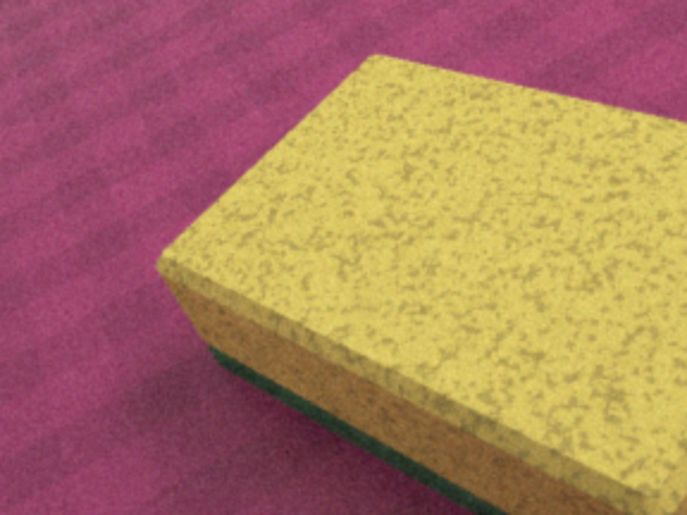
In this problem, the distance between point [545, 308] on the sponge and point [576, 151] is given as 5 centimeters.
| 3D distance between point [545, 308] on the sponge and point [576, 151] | 5 centimeters |
